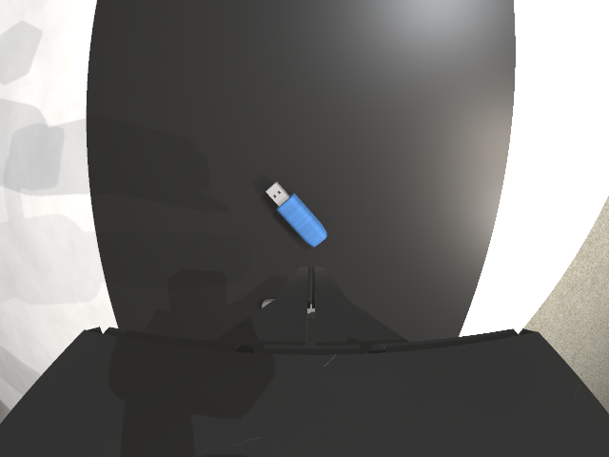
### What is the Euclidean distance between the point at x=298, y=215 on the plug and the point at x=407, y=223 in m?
0.071 m

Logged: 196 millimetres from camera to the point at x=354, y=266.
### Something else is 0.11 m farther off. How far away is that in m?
0.306 m

